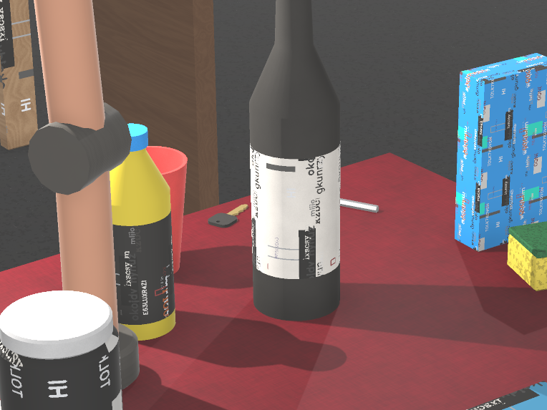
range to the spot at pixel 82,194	1.28 meters.
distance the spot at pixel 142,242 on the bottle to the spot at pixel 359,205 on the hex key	0.34 meters.
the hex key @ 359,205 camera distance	1.66 meters.
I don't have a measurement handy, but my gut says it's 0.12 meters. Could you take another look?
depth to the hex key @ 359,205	1.66 meters.
